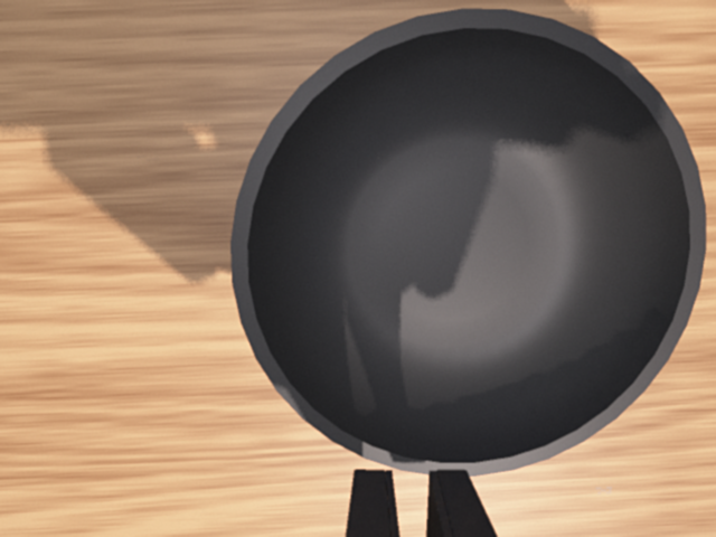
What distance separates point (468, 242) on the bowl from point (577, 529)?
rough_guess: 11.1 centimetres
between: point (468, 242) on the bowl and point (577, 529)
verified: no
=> 8 centimetres
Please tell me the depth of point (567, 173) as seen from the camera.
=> 11.3 centimetres
